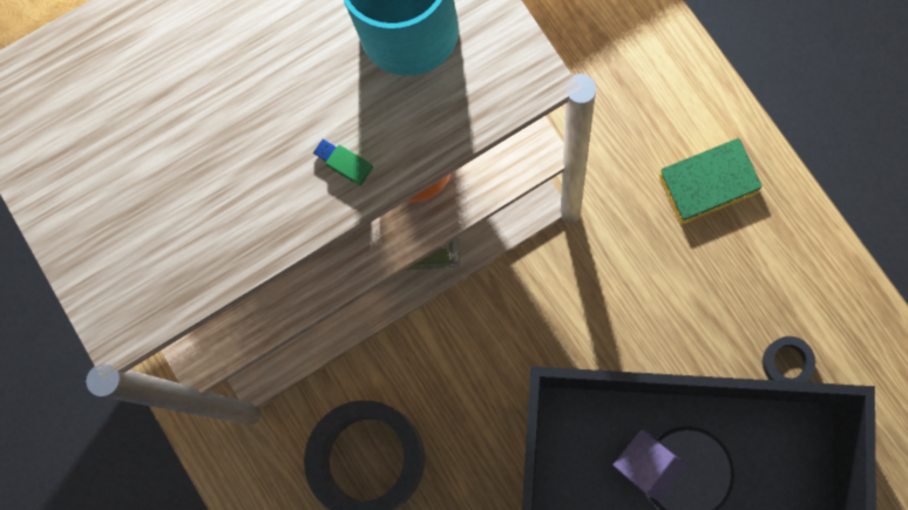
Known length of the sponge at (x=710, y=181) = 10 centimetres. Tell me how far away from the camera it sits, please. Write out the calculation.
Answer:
Actual span: about 10.0 cm, as given
Endpoints: (668, 197), (751, 164)
Apparent span = sqrt((751 - 668)^2 + (197 - 164)^2) = 89 px
Focal length: about 1170 px
Distance from the camera = focal length * actual span / apparent span = 1170 * 10.0 / 89 = 131.5 cm
